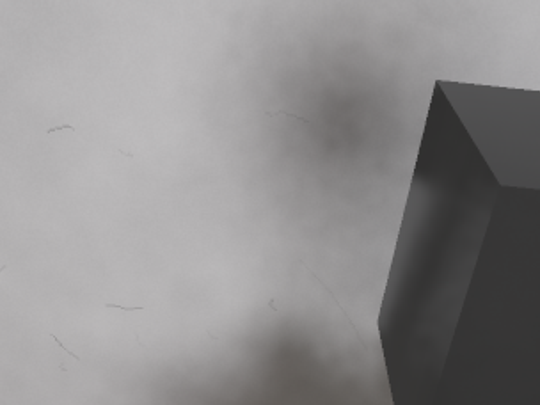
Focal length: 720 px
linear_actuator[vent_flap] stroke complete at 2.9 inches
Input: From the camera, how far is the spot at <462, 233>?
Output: It's roughly 6.6 inches from the lens.
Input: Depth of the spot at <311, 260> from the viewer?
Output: Somewhere near 9.3 inches.
